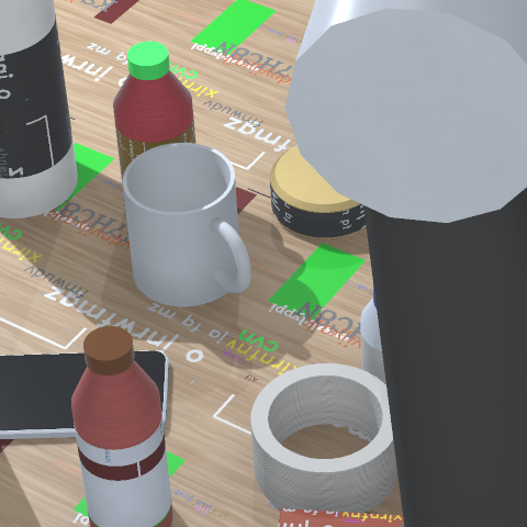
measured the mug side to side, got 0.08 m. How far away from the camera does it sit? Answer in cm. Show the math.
True size ≈ 8.0 cm (your figure)
Edge pixels: (128, 233), (236, 215)
Size in the image = √((236 − 128)² + (233 − 215)²) = 109 px
Focal length ≈ 2030 px
Depth = focal length × true size ÷ size in the image = 2030 × 8.0 ÷ 109 = 149.0 cm
